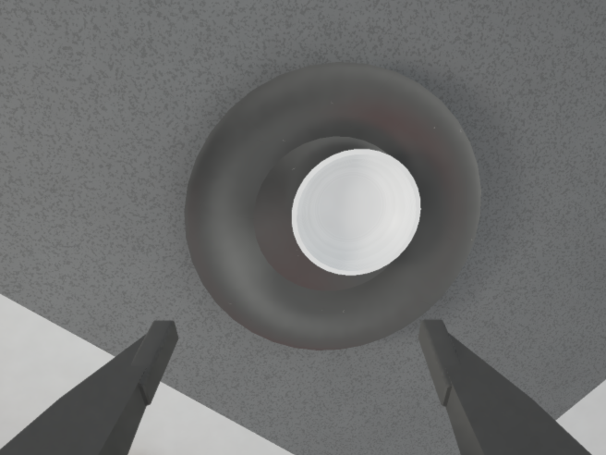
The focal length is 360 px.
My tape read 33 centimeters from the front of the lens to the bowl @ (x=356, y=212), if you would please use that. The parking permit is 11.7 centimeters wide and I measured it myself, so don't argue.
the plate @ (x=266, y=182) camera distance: 31.7 centimeters.
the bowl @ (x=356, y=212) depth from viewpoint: 33 centimeters.
